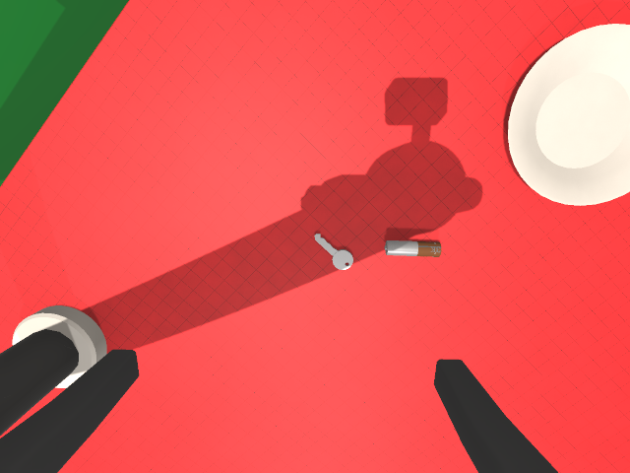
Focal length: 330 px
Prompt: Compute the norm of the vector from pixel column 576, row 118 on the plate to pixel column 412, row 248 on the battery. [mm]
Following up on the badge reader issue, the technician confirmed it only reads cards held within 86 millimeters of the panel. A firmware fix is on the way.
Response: 176

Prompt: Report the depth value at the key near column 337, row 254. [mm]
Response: 324

